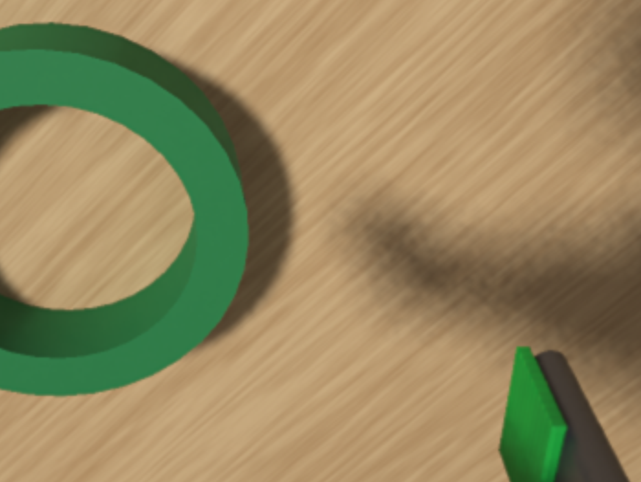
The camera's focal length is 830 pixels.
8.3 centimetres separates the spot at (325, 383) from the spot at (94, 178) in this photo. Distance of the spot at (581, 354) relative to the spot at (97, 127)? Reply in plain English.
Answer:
I get 14.1 centimetres.
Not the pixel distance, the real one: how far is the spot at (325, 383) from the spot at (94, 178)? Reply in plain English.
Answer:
I get 8.3 centimetres.
